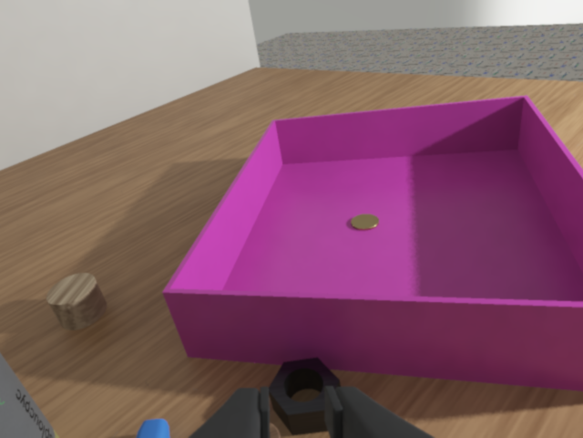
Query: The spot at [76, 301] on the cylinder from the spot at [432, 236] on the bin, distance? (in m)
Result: 0.263 meters.
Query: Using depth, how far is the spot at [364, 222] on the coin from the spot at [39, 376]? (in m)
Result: 0.261 meters.
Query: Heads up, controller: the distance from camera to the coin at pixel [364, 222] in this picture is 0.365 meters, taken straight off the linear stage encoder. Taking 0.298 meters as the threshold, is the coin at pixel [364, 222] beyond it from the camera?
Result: Yes.
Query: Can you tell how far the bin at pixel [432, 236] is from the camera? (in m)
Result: 0.338 meters.
